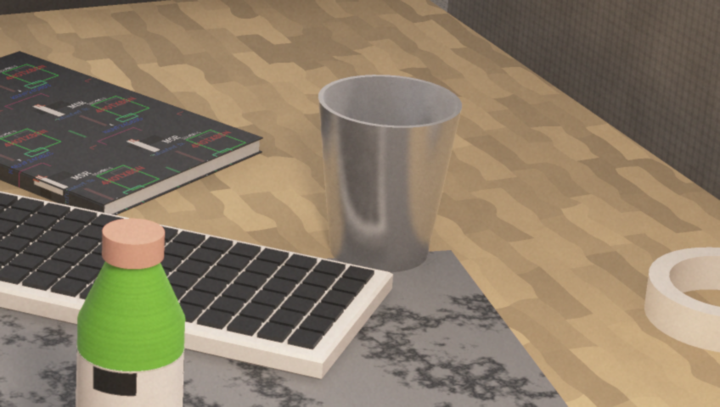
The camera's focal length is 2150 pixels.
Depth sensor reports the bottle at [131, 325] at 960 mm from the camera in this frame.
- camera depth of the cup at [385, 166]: 1237 mm
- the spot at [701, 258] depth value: 1273 mm
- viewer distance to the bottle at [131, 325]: 960 mm
